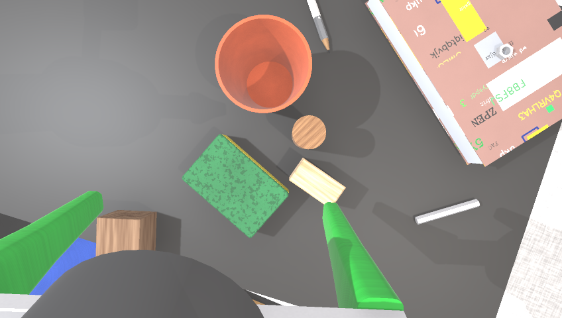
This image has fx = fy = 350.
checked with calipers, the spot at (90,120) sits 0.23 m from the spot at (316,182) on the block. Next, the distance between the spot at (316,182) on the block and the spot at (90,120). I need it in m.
0.23 m

